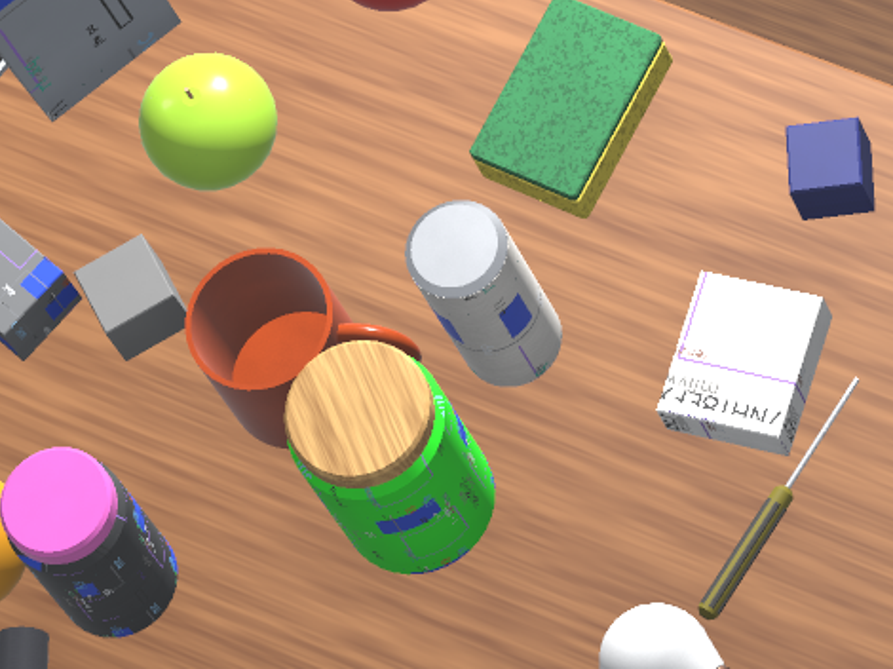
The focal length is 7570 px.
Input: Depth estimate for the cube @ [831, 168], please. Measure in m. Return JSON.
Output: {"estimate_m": 3.88}
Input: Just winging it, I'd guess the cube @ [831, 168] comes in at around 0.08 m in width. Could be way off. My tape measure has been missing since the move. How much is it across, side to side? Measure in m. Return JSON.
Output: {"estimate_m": 0.04}
